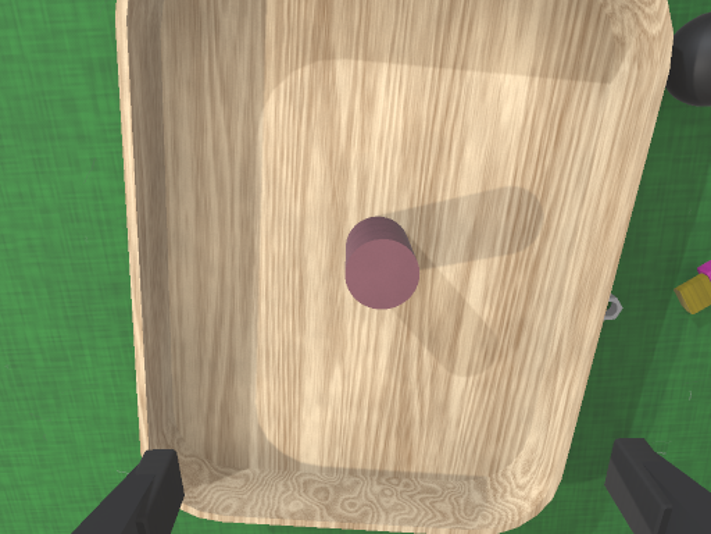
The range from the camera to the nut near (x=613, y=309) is 28.4 cm.
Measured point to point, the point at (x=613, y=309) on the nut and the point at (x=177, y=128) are 25 cm apart.
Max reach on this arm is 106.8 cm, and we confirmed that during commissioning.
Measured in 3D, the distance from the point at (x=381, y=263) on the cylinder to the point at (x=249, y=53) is 11.7 cm.
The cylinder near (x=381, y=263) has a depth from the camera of 22.8 cm.
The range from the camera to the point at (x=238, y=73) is 24.2 cm.
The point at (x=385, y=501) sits 29.9 cm from the camera.
